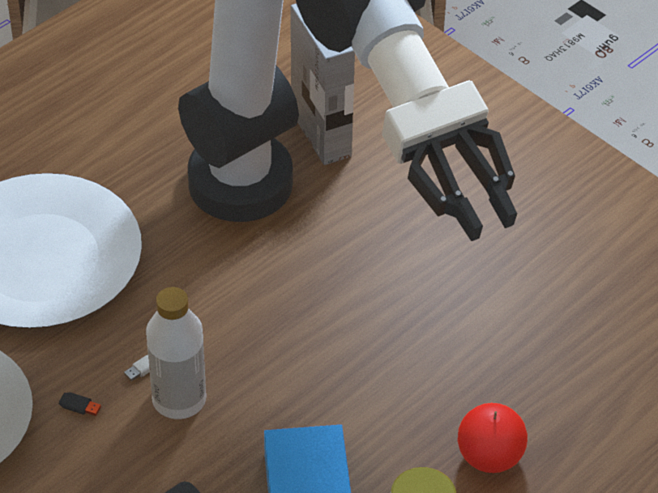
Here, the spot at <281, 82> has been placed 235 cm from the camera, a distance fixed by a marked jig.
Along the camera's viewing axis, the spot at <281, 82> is 235 cm out.
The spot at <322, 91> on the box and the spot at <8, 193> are 41 cm apart.
